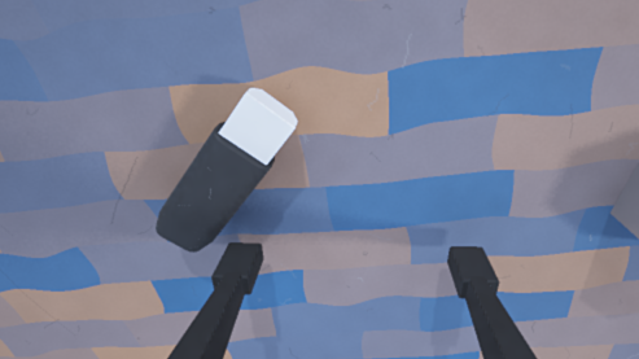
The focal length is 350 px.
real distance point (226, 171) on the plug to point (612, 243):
12.6 cm
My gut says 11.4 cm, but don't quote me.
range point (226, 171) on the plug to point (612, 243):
12.6 cm
